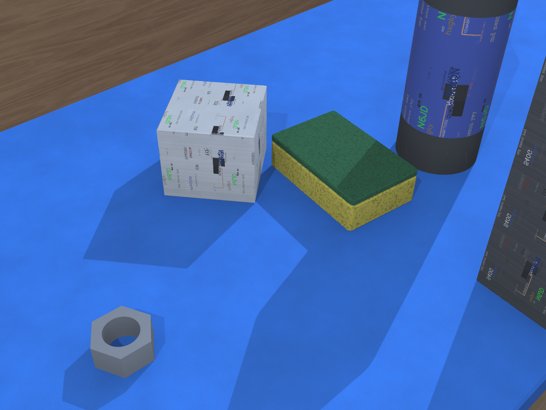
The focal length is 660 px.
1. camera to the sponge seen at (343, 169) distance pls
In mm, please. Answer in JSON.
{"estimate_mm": 543}
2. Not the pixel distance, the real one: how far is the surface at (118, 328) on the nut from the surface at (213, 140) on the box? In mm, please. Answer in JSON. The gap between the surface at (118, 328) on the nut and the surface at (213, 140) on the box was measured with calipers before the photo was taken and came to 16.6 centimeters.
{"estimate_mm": 166}
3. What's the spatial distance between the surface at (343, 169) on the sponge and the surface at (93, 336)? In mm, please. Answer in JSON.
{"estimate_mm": 240}
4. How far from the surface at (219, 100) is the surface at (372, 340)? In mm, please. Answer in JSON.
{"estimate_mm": 239}
